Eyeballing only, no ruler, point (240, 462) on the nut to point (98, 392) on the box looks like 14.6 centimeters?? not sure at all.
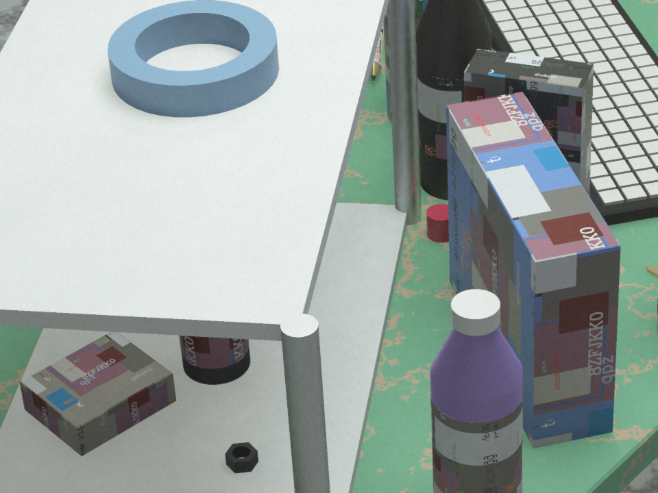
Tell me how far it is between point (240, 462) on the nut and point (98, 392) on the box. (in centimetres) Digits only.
11.7
